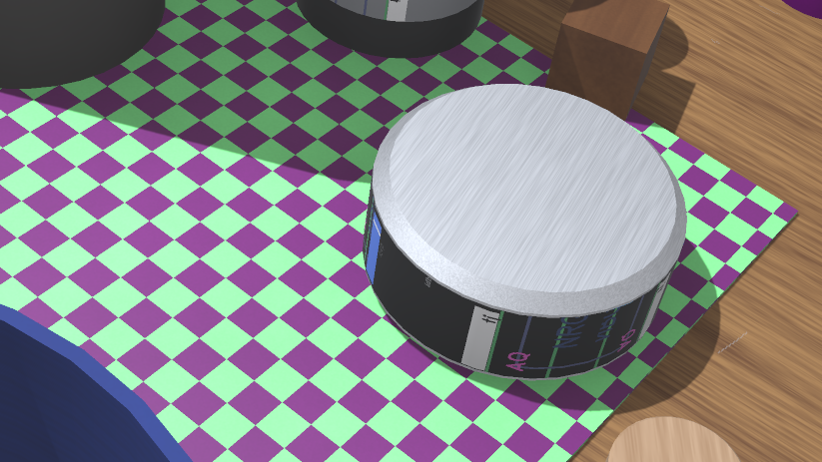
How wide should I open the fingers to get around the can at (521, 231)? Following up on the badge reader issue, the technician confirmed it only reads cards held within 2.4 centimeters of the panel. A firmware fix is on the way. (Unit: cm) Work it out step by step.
Depth ≈ 35.6 cm
Opposite edges: (371, 177), (667, 285)
Size in pixels = √((667 − 371)² + (285 − 177)²) = 315 px
Focal length ≈ 1370 px
Physical size = depth × size in pixels / focal length = 35.6 × 315 / 1370 = 8.2 cm
